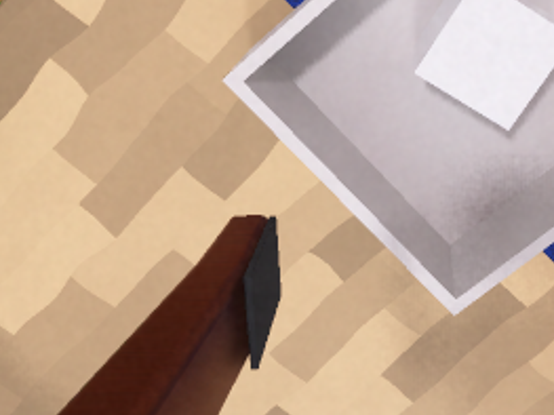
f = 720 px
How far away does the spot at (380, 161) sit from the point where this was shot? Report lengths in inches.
16.6 inches
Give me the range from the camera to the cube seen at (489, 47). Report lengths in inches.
12.8 inches
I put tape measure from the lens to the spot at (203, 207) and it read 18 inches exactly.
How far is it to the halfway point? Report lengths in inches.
9 inches
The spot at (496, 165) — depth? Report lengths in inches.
16.1 inches
